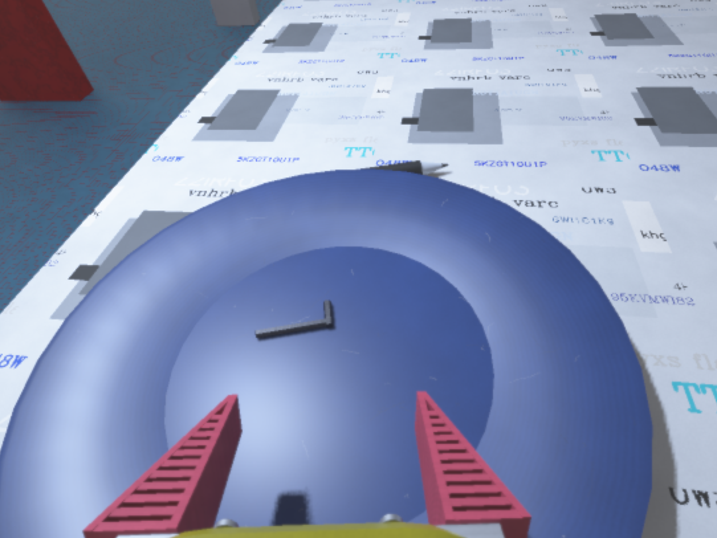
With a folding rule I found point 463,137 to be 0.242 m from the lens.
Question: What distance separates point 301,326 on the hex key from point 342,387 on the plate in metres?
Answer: 0.028 m

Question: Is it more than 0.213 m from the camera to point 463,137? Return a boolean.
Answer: true

